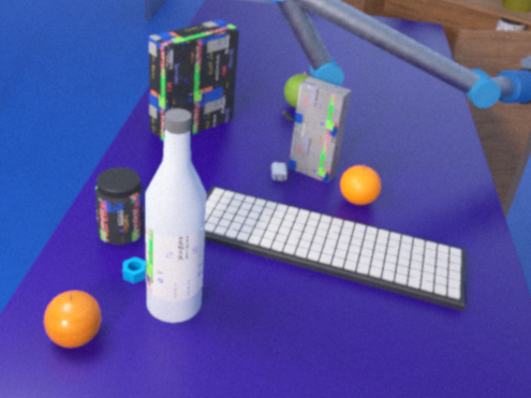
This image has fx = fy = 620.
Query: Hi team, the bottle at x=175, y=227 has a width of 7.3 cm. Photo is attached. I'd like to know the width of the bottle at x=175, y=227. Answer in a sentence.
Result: The bottle at x=175, y=227 has a width of 7.3 cm.
